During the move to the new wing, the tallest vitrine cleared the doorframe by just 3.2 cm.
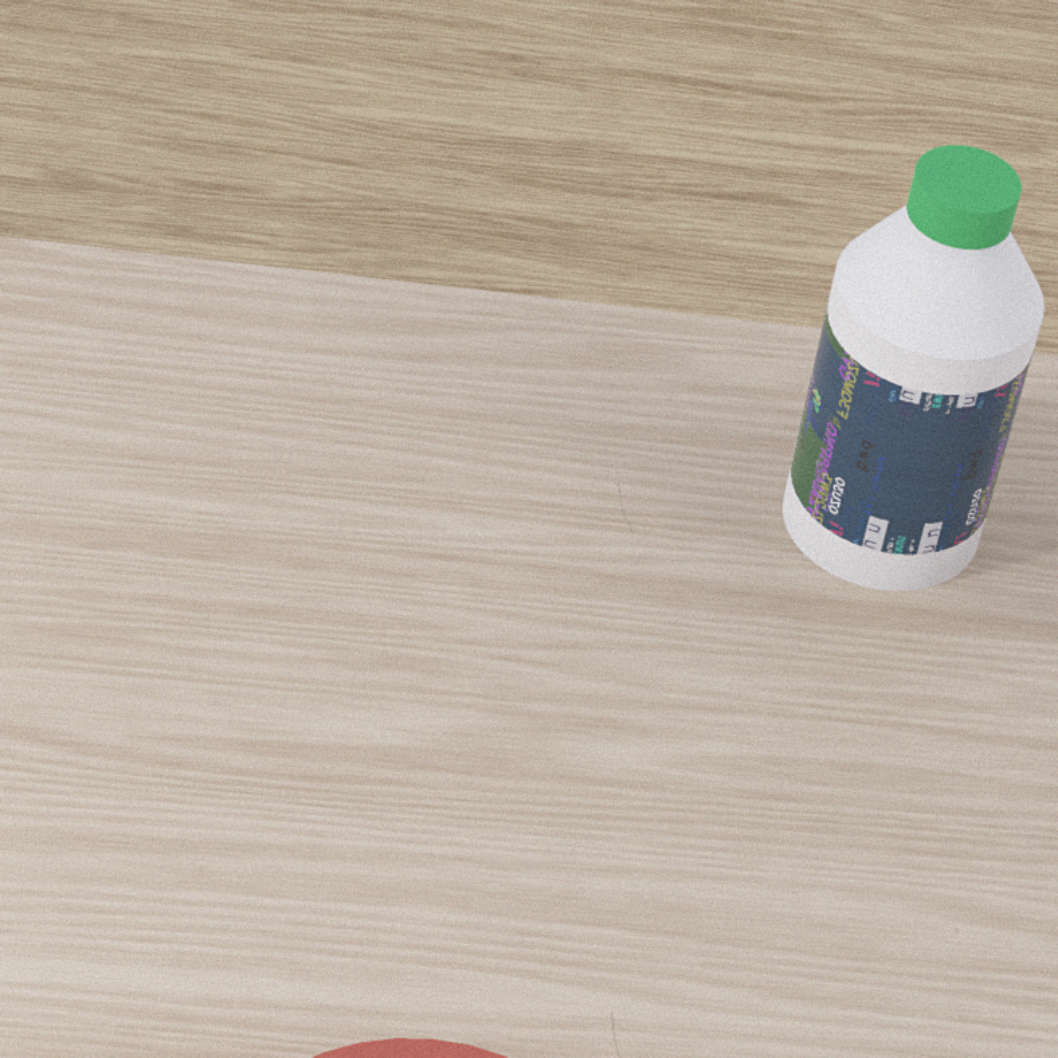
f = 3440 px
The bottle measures 5.9 cm across.
